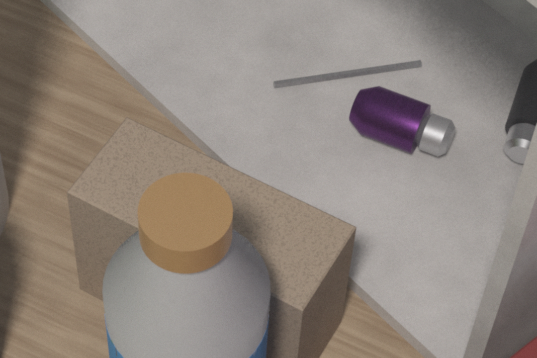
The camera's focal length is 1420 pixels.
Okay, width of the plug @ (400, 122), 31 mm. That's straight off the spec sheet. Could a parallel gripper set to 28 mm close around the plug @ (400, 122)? No
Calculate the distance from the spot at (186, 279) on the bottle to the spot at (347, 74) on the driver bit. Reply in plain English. The distance from the spot at (186, 279) on the bottle to the spot at (347, 74) on the driver bit is 319 mm.
